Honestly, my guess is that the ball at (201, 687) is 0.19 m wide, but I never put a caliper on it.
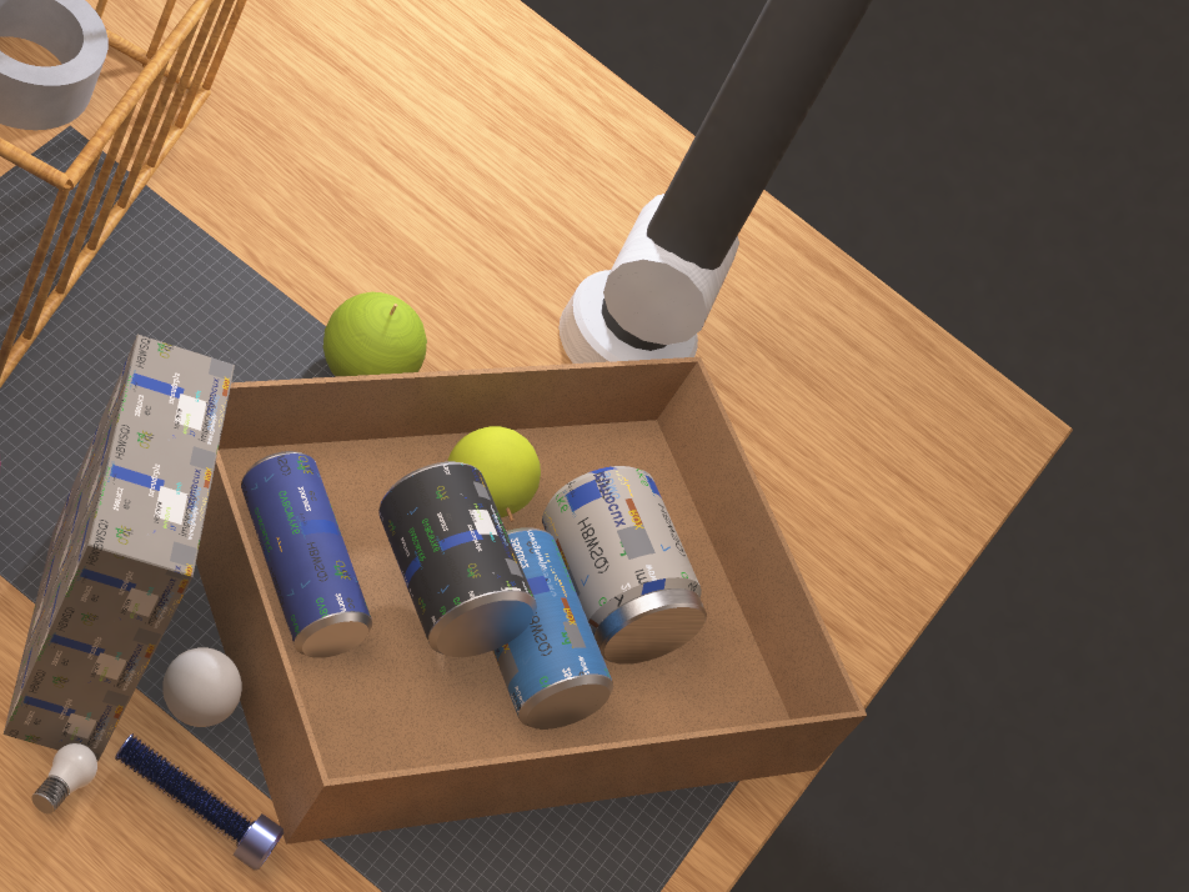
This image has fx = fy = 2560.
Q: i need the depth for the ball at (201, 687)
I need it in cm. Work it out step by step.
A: True size ≈ 4.8 cm
Opposite edges: (162, 687), (240, 687)
Size in pixels = 240 - 162 = 78 px
Depth = focal length × true size / size in pixels = 2560 × 4.8 / 78 = 157.5 cm
